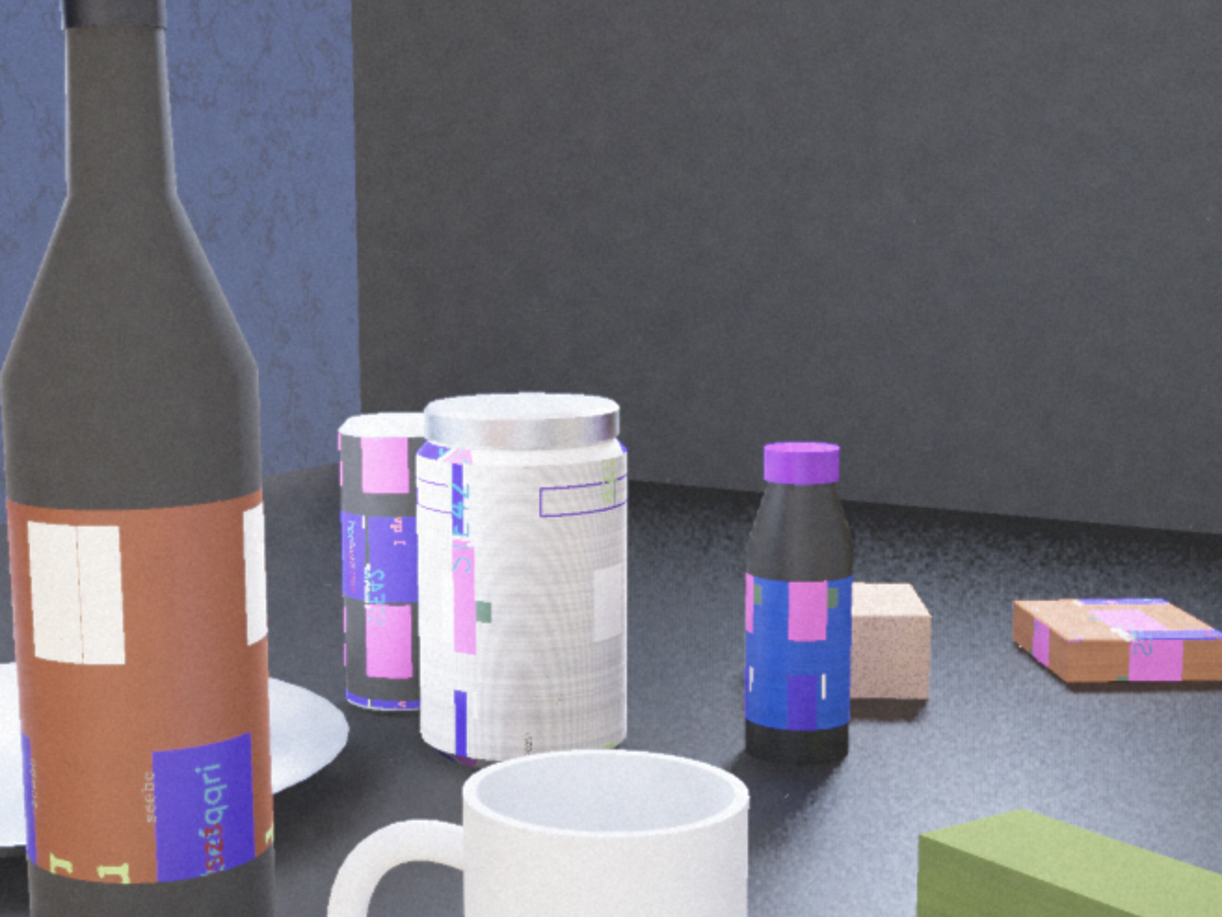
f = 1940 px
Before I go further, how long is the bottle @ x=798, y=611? 5.2 in
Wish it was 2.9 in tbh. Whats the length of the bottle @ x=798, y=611 5.2 in
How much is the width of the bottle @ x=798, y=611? 1.6 in
